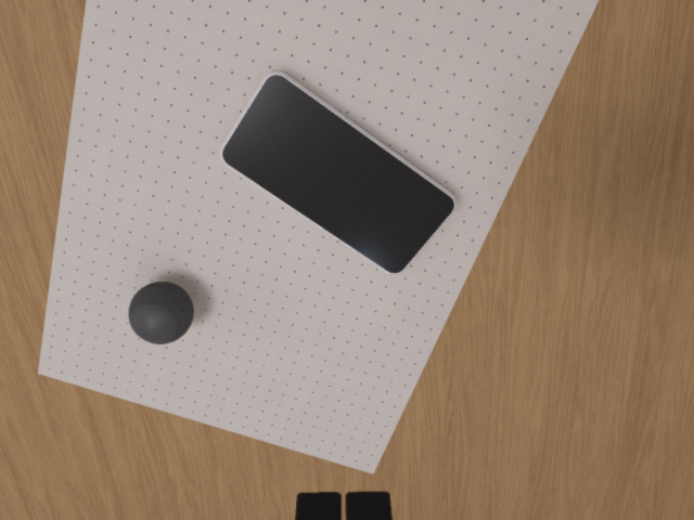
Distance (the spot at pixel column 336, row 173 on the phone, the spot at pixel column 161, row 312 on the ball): 145 millimetres.
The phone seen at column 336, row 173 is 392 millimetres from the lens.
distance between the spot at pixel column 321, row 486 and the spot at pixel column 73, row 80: 374 millimetres.
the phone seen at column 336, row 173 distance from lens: 392 millimetres.
